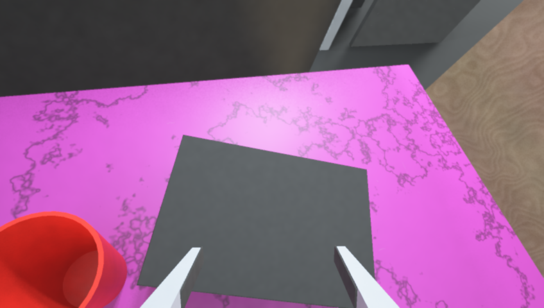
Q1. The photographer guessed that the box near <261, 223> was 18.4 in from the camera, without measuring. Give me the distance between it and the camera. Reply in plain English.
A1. Somewhere near 8.8 in.

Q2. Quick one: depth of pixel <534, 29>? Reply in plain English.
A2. It's 16.9 in away.

